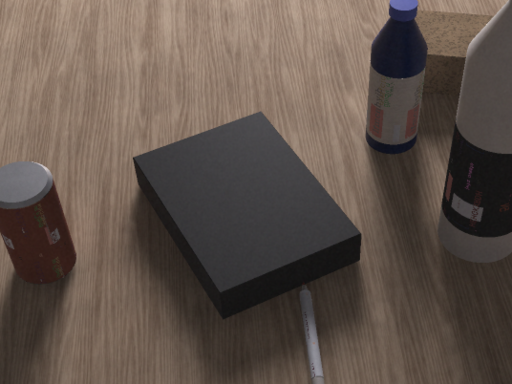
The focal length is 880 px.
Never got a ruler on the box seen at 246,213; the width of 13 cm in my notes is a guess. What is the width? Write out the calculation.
Depth ~ 94.8 cm
Endpoints: (179, 250), (308, 170)
Size in pixels = sqrt((308 - 179)**2 + (250 - 170)**2) = 152 px
Physical size = depth * size in pixels / focal length = 94.8 * 152 / 880 = 16.4 cm
